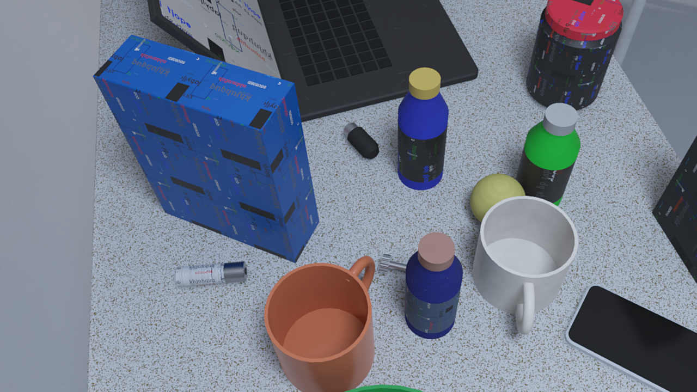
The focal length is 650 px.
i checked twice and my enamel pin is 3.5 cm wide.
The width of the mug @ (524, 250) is 8.4 cm.
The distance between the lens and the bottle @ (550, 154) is 62.3 cm.
